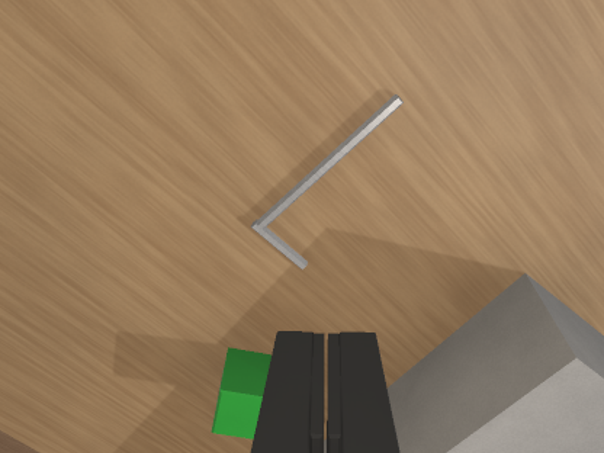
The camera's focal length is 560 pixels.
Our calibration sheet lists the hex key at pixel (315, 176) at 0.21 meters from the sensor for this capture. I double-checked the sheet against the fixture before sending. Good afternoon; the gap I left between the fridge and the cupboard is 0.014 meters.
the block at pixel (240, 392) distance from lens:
0.233 meters
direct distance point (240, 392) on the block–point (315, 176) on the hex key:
0.097 meters
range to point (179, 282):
0.239 meters
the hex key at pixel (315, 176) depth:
0.21 meters
